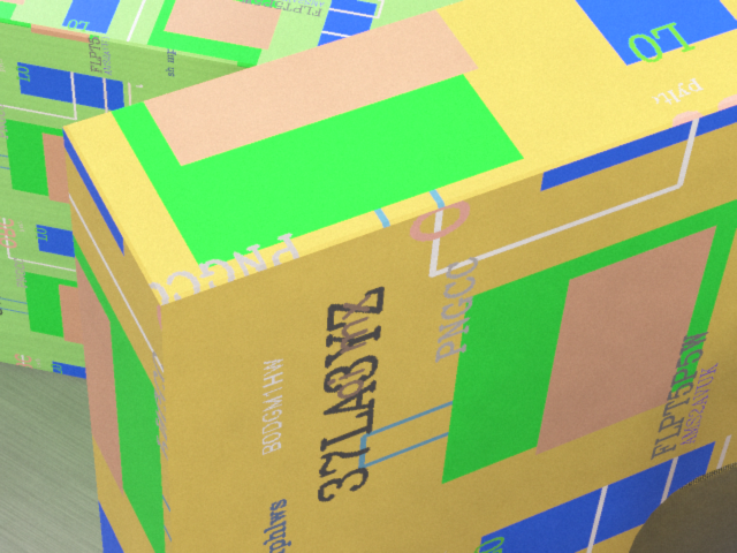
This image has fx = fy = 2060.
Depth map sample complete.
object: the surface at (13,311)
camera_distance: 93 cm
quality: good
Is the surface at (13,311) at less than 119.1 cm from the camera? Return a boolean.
true
